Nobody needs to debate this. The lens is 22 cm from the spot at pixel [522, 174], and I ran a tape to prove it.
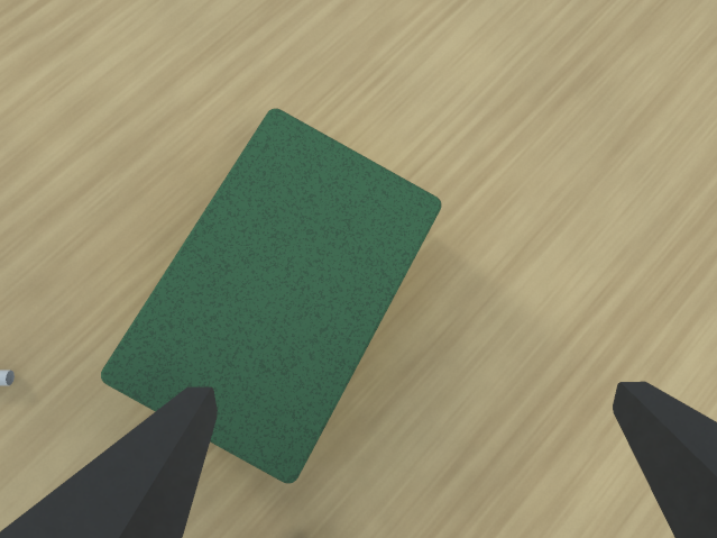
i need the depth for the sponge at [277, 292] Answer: 17 cm
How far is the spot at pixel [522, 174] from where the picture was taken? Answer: 22 cm
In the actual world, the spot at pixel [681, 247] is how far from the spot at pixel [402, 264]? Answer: 13 cm
